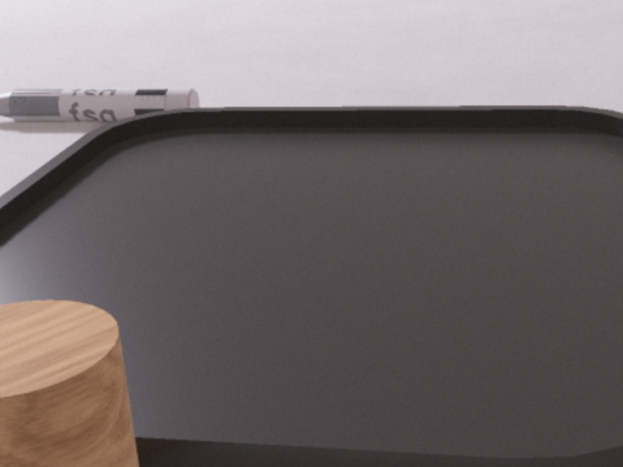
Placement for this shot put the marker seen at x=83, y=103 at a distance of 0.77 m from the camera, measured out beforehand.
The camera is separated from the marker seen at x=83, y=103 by 0.77 m.
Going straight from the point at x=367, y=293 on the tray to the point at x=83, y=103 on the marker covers 0.355 m.
